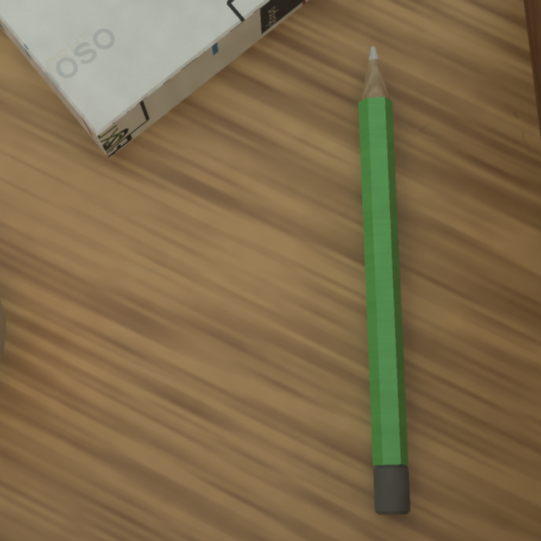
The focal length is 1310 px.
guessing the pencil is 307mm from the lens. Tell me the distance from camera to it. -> About 390mm
